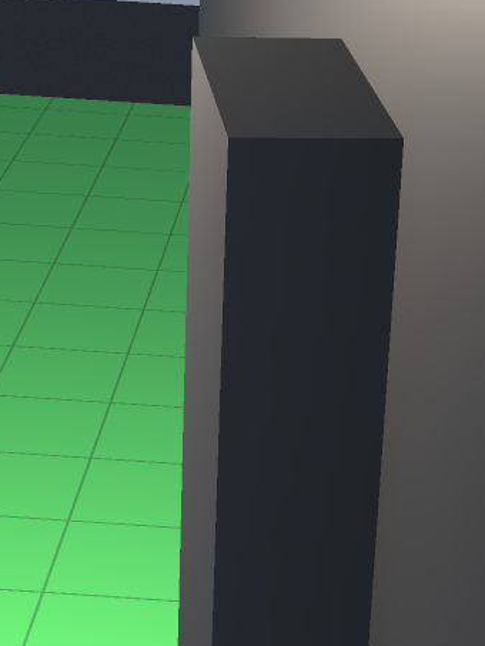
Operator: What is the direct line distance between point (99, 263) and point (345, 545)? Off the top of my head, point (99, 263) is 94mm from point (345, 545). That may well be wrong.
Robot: about 703mm
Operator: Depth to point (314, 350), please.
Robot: about 282mm
